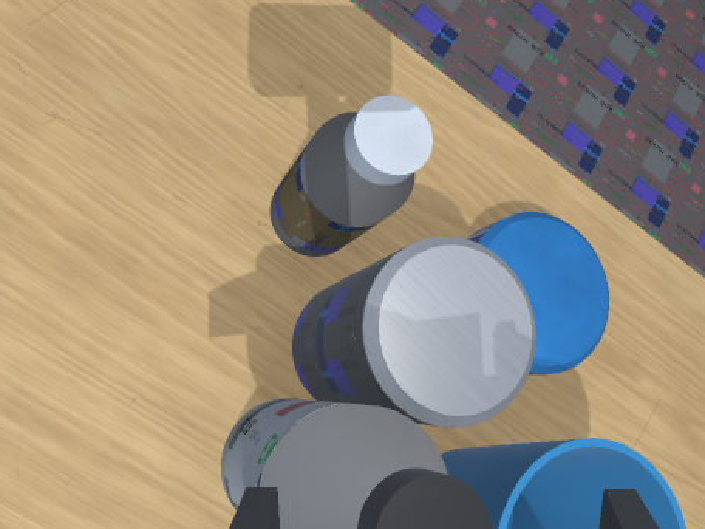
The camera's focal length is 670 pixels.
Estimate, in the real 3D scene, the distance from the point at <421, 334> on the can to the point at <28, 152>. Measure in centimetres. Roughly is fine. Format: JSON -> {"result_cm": 21}
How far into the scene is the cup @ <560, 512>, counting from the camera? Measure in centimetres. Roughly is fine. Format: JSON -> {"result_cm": 32}
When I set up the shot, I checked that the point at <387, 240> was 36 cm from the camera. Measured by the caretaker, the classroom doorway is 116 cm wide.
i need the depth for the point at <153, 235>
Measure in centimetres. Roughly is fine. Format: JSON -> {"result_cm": 33}
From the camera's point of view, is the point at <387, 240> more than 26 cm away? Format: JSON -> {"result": true}
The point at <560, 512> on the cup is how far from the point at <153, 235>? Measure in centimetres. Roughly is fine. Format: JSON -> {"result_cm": 23}
